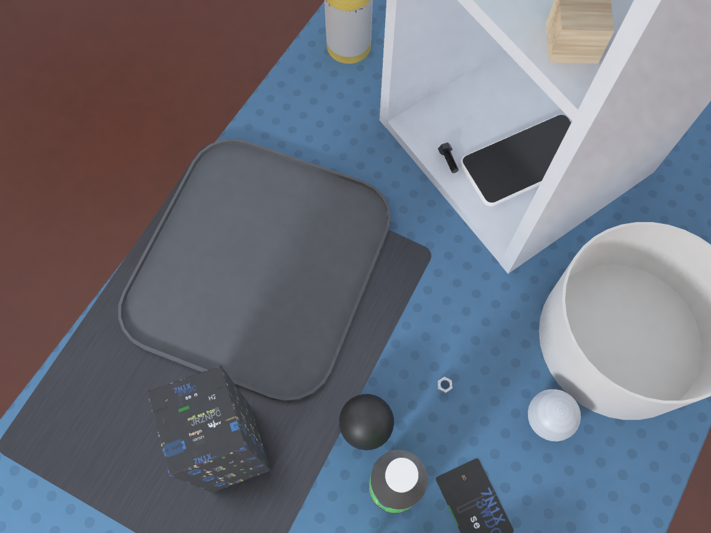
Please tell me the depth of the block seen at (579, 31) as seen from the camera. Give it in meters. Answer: 0.563 m
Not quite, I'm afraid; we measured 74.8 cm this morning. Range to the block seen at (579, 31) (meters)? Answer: 0.748 m
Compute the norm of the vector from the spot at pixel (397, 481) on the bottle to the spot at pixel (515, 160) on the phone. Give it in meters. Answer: 0.602 m
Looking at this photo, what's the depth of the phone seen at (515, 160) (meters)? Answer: 1.224 m
